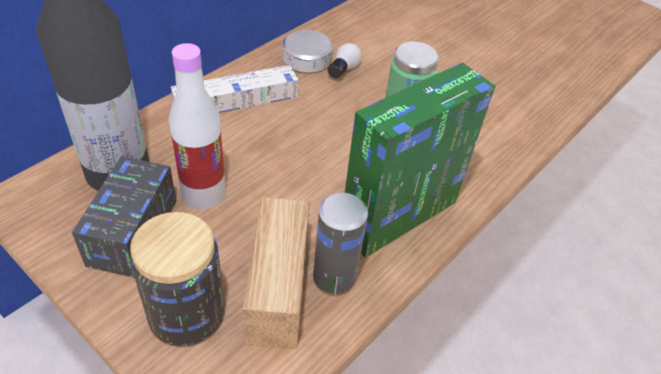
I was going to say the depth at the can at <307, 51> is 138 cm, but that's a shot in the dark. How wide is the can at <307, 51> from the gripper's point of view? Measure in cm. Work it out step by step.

Distance ≈ 100.8 cm
Endpoints: (283, 50), (331, 52)
Apparent span = √((331 - 283)² + (52 - 50)²) = 48 px
Focal length ≈ 600 px
Real span = distance · apparent span / focal length = 100.8 · 48 / 600 = 8.1 cm
